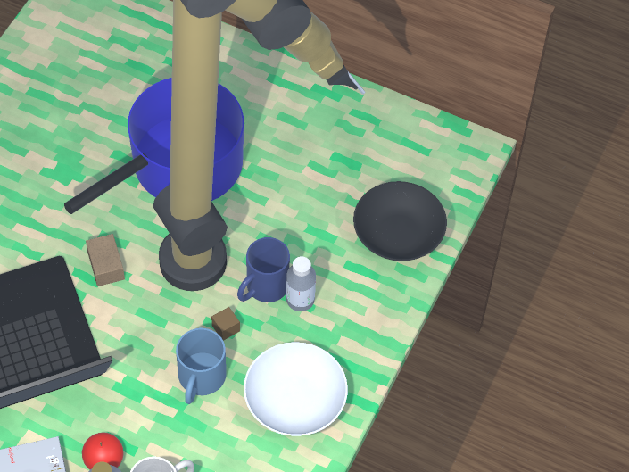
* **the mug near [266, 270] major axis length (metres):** 0.11
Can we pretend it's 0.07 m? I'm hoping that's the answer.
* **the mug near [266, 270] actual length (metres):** 0.11
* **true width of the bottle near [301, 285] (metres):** 0.05
